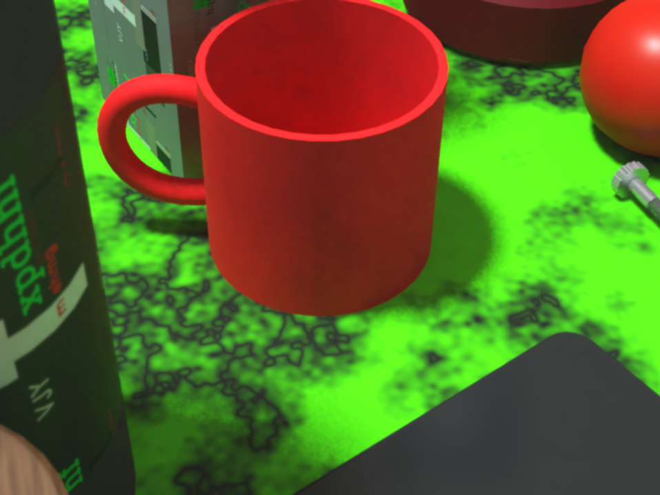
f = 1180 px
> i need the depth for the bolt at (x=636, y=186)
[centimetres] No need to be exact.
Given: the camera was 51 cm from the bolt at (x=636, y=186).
51 cm.
